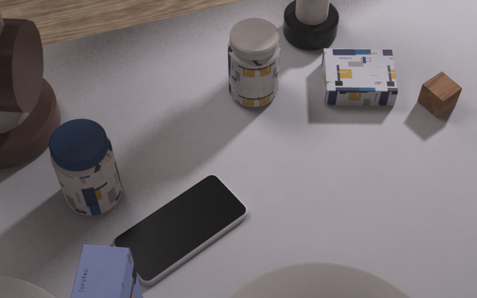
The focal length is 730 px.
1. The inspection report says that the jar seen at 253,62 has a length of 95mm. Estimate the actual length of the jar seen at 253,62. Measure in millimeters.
95mm
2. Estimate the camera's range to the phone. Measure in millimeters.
About 689mm
